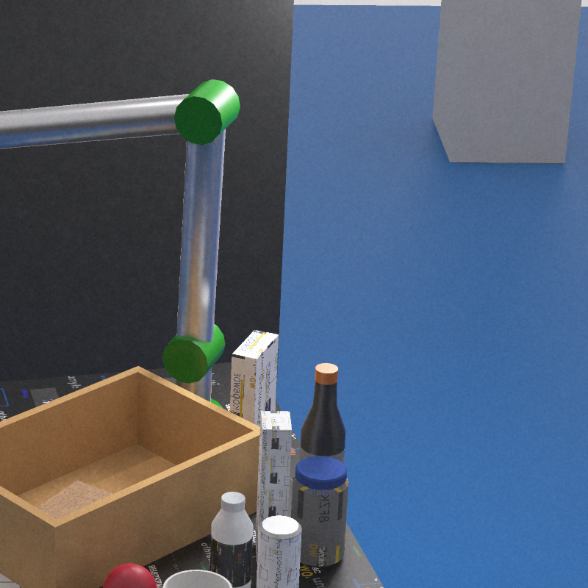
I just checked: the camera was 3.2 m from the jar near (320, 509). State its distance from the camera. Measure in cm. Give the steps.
Distance = 320.0 cm (given)
So the depth is 320.0 cm.
